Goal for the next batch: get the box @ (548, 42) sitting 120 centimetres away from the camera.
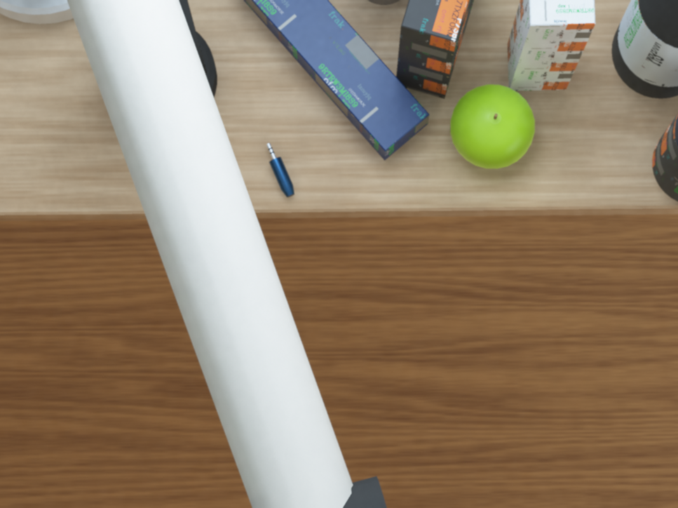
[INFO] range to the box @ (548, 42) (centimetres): 146
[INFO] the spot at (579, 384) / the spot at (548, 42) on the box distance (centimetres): 106
